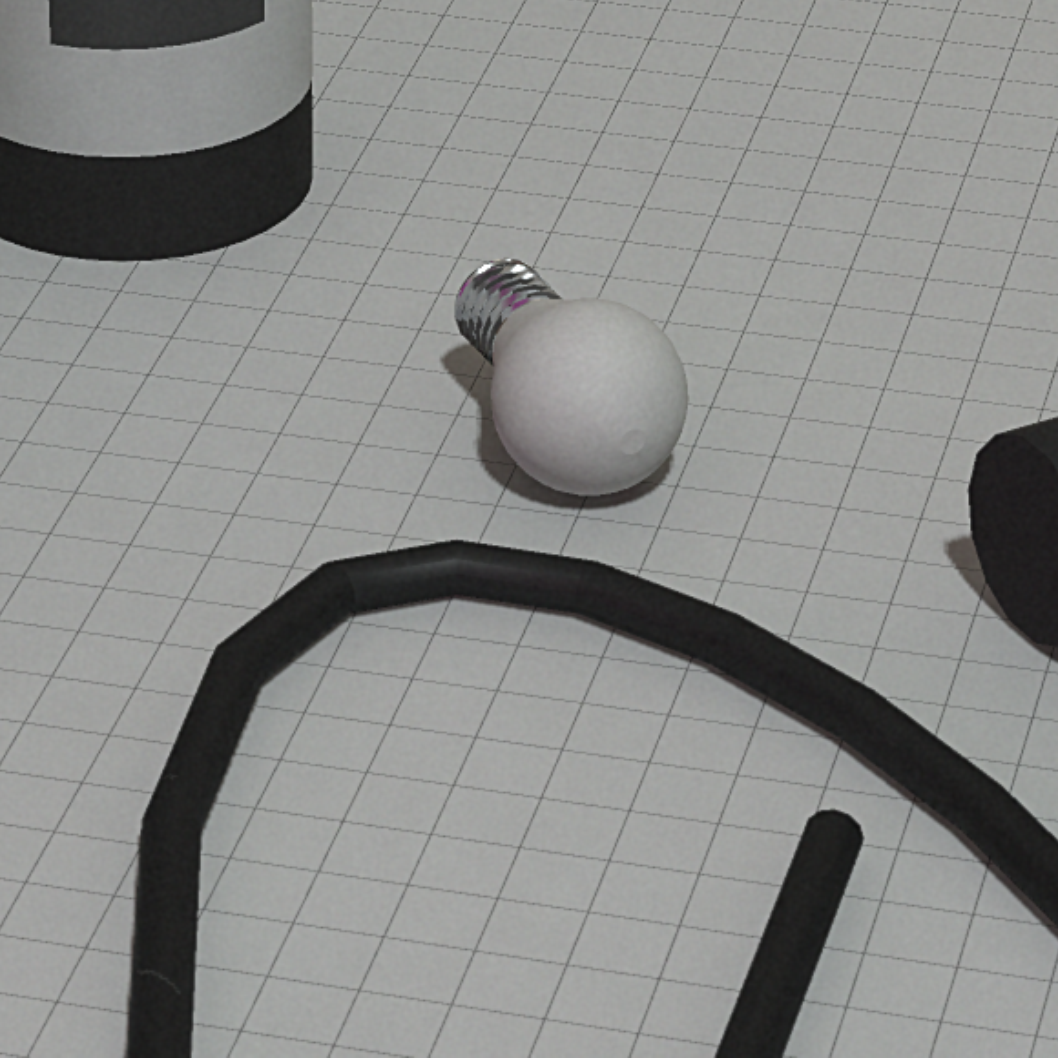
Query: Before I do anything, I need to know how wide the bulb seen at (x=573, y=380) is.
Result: 0.022 m.
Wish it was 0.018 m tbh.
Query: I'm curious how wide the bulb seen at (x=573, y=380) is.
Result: 0.022 m.
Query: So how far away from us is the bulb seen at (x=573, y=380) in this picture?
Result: 0.642 m.
